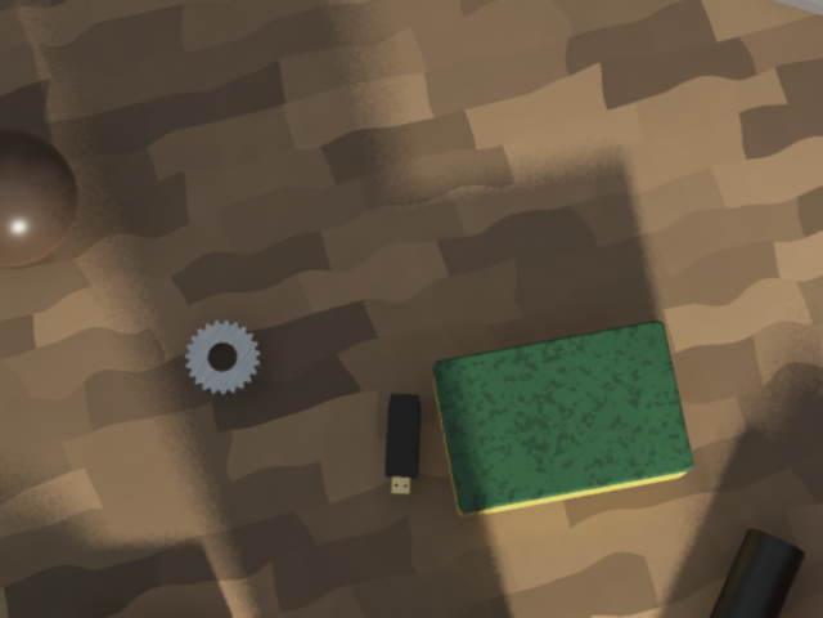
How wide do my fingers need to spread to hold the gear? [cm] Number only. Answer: 3
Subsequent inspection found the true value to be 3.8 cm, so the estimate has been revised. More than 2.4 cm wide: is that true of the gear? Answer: yep
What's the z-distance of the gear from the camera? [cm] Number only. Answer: 94.5
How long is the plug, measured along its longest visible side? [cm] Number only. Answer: 5.2
